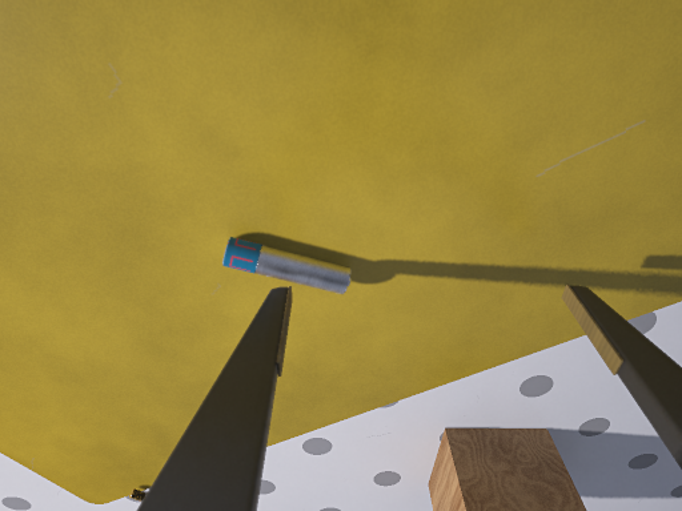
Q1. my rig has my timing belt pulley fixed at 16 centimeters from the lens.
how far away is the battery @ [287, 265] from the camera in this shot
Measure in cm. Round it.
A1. 14 centimeters

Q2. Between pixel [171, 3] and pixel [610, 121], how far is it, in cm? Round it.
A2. 13 centimeters

